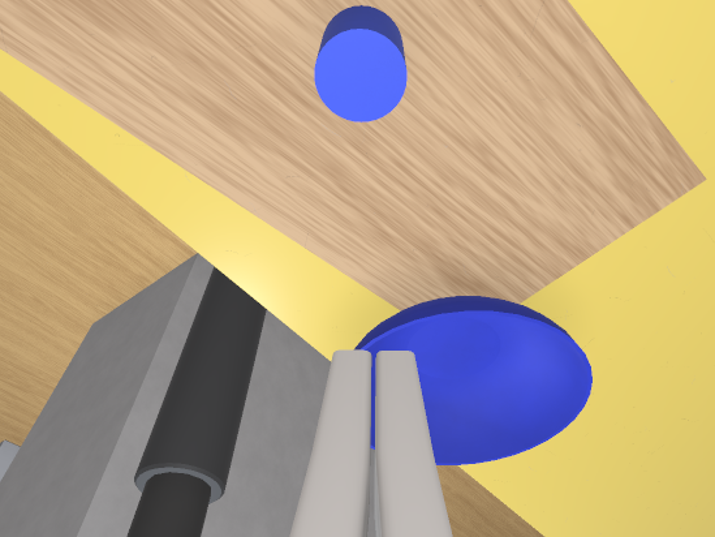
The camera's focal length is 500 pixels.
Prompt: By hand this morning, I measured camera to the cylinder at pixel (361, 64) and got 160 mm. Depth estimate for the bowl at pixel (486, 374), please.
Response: 300 mm.

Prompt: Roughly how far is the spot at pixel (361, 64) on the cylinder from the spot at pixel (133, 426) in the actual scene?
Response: 697 mm.

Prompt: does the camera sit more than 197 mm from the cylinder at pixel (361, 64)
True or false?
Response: False.

